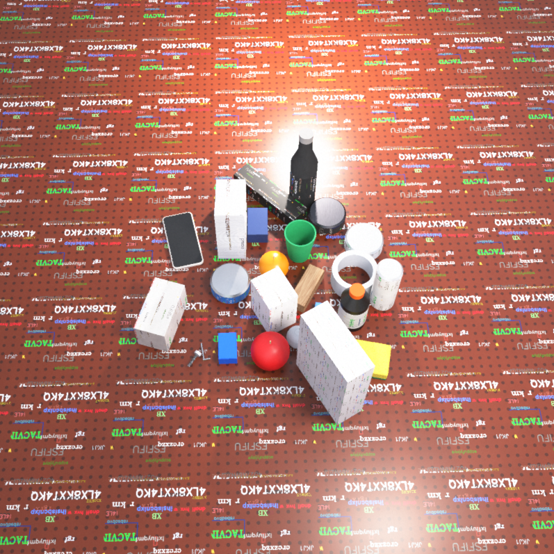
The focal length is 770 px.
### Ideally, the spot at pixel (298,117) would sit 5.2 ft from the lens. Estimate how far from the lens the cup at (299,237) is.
5.6 ft.

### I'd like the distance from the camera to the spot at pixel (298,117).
6.3 ft.

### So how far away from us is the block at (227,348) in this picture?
5.2 ft.

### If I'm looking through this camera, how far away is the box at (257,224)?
5.6 ft.

